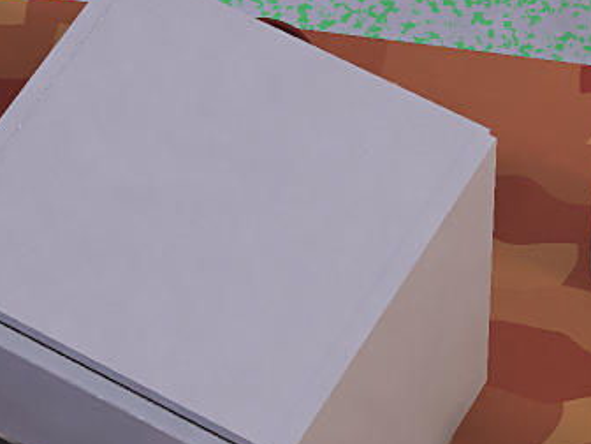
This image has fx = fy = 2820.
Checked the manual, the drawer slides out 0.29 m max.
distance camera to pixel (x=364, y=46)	1.95 m
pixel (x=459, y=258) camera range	1.61 m
